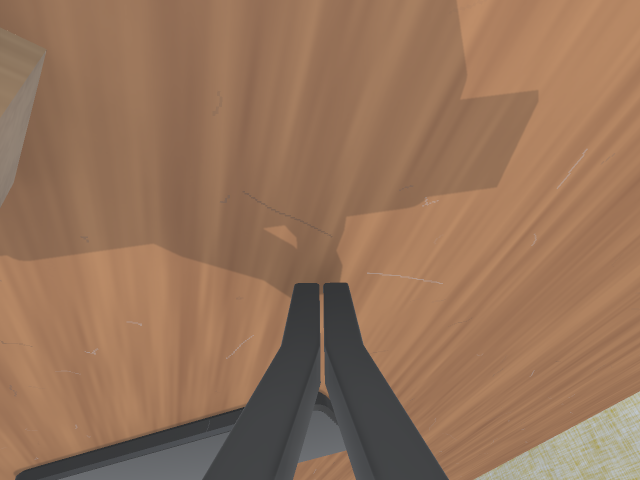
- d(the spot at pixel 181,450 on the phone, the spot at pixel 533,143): 7 inches.
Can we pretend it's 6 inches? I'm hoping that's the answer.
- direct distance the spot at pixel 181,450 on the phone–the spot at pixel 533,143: 7 inches.
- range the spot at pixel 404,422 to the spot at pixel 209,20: 3 inches.
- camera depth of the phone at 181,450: 7 inches.
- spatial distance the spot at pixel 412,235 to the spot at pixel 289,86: 2 inches.
